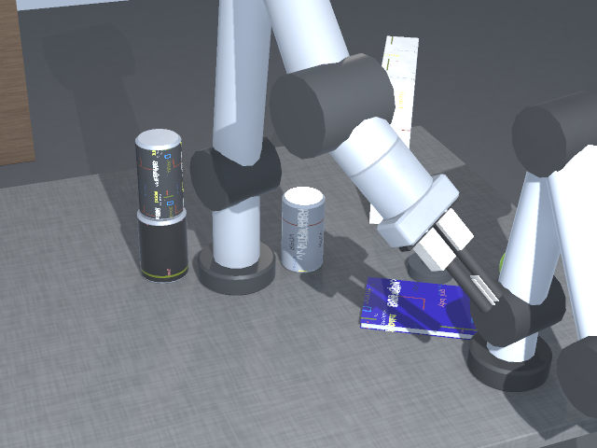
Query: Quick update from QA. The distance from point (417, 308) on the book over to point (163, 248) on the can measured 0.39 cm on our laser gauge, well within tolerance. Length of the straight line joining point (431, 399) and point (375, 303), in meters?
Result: 0.21m
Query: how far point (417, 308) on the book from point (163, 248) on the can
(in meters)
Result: Roughly 0.39m. The 0.39 cm figure must have the wrong number or unit.
